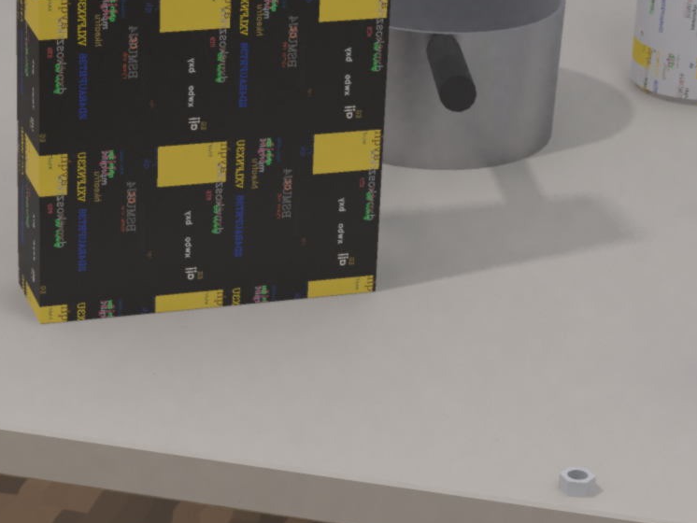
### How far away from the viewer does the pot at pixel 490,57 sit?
175 centimeters

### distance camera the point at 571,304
159 centimeters

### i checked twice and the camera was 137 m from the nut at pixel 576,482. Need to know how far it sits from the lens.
I think there's been a mix-up: it looks like 137 centimeters, not 137 m.

